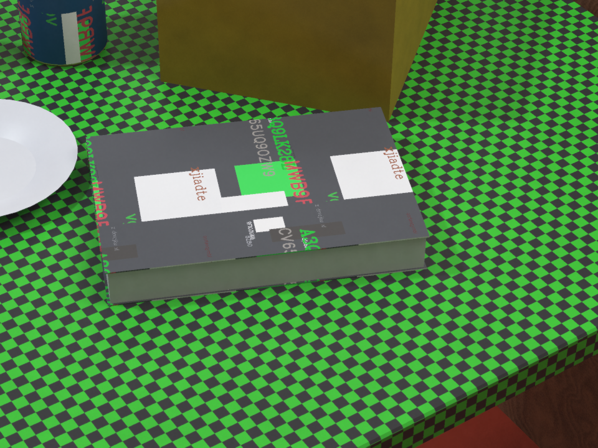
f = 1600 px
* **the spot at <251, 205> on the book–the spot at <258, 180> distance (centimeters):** 3
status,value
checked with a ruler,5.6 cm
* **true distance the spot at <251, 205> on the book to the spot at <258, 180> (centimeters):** 5.6
